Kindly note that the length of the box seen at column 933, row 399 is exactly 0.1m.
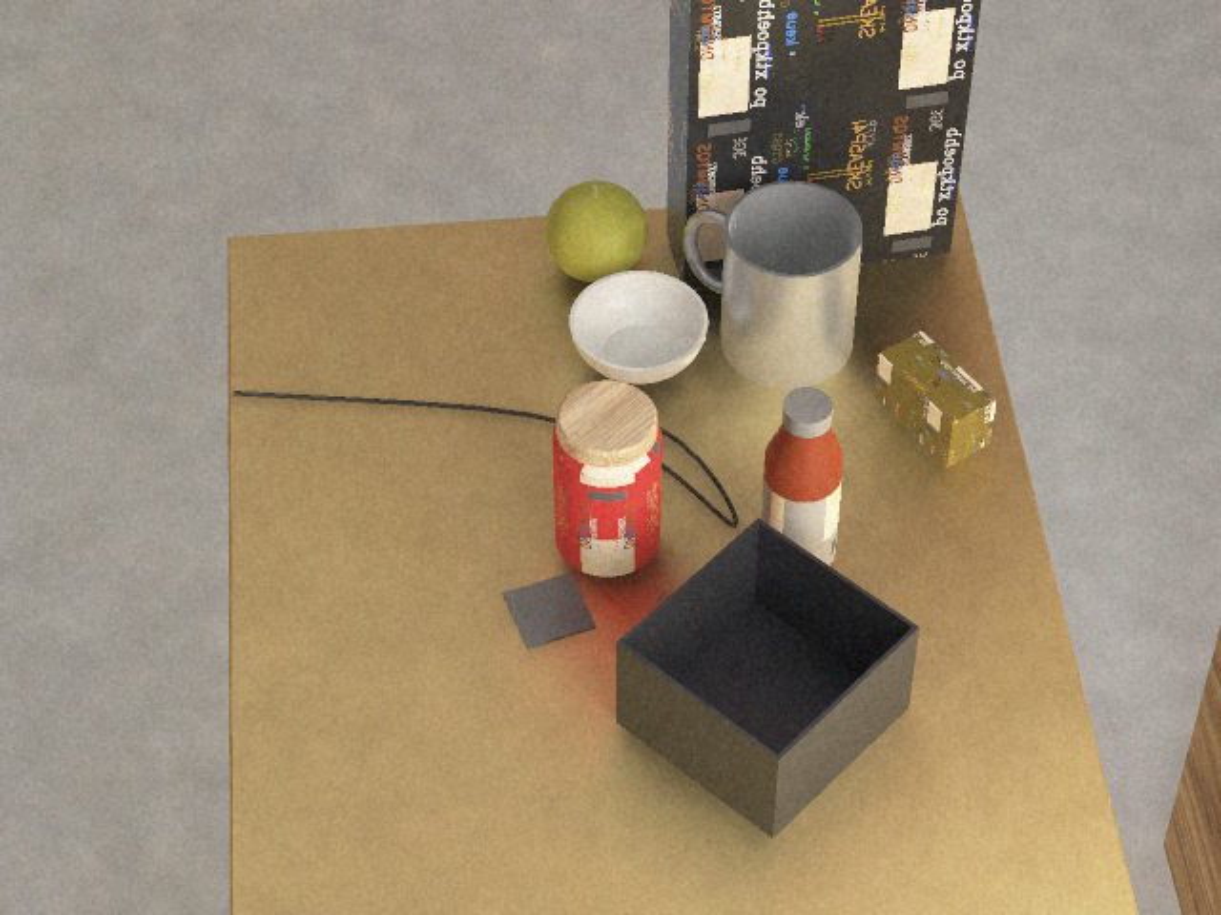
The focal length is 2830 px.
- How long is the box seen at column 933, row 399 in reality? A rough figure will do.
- 0.1m.
